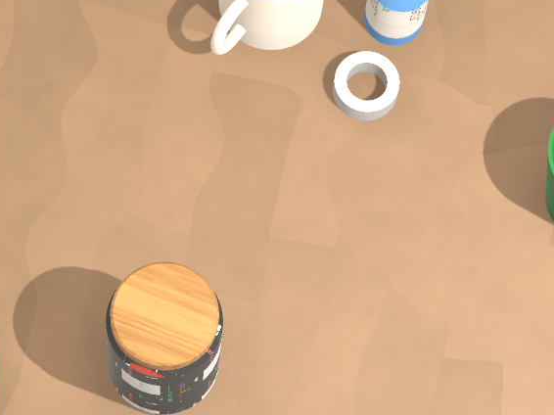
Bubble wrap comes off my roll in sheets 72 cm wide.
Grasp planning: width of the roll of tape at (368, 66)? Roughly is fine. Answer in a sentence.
Edge to edge, the roll of tape at (368, 66) spans 5 cm.
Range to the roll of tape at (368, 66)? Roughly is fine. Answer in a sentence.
The distance between the lens and the roll of tape at (368, 66) is 205 cm.
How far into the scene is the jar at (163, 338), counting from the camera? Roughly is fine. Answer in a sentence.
Seen from the camera, the jar at (163, 338) lies at a depth of 185 cm.
